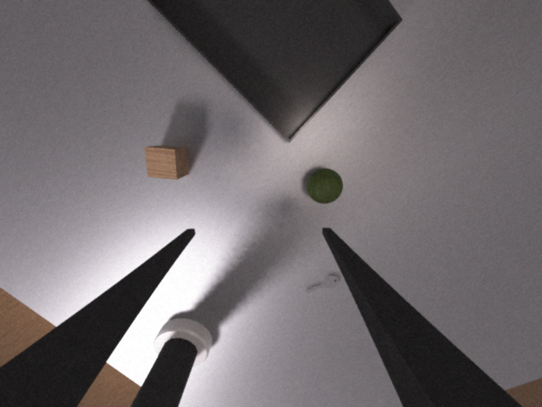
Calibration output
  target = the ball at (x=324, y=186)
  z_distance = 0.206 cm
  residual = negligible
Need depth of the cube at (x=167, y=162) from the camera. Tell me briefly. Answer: 0.209 meters or so.
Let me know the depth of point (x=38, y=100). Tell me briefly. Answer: It's 0.223 meters away.
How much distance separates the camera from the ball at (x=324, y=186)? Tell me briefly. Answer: It looks closer to 0.206 meters, so I'd double-check that 0.206 cm.
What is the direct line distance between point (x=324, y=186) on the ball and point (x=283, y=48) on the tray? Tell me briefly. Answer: Somewhere around 0.143 meters.
